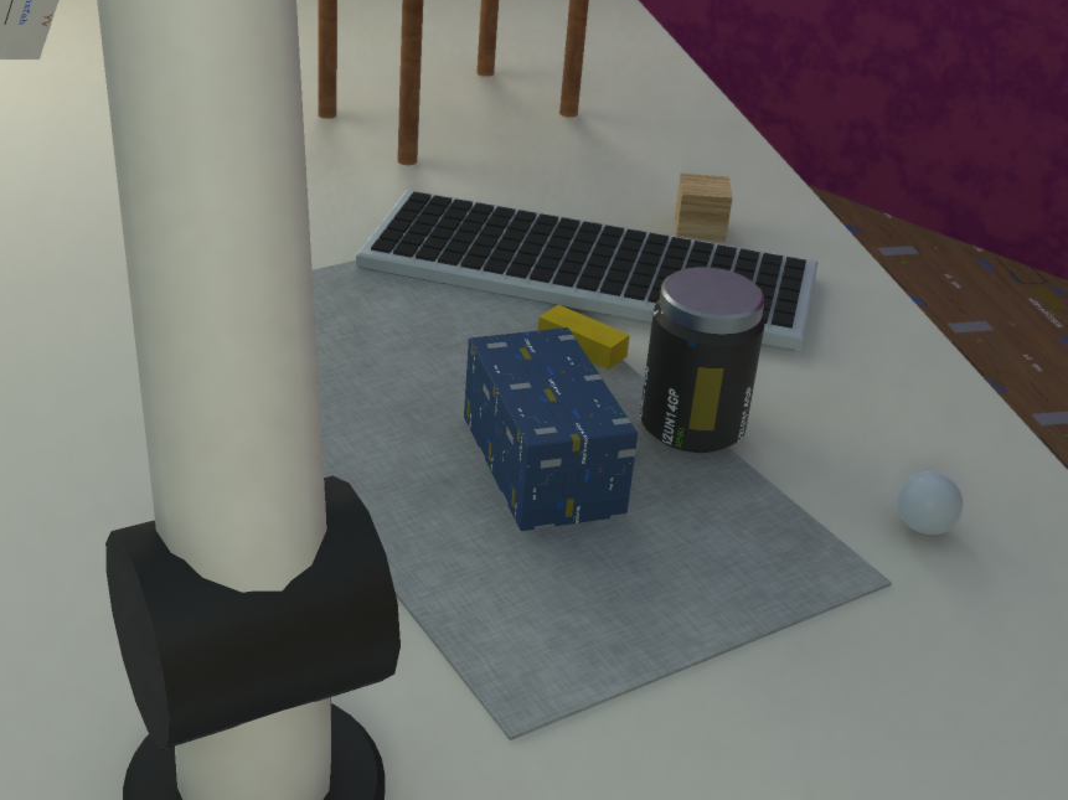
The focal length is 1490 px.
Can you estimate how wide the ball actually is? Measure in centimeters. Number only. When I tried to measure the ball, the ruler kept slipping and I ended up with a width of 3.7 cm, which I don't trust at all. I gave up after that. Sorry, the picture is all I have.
3.8

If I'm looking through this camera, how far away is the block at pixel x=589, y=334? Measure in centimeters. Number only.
110.1

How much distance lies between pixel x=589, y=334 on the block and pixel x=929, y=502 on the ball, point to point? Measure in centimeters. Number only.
28.1

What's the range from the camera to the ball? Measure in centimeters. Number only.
92.4

